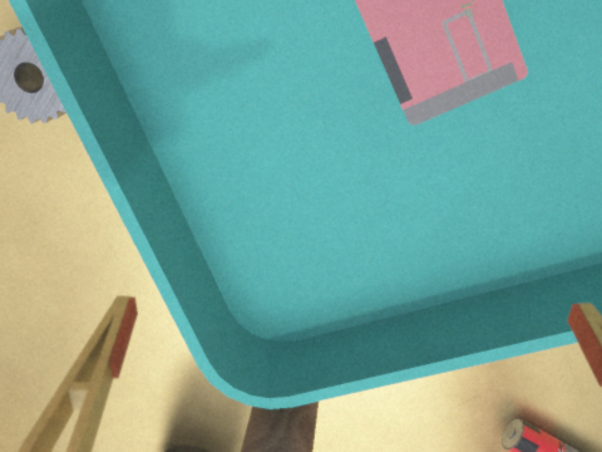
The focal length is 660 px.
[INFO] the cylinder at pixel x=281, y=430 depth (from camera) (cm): 31.9
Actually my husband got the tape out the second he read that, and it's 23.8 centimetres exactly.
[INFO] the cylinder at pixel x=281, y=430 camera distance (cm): 23.8
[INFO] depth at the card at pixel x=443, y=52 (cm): 21.1
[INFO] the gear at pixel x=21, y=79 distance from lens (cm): 22
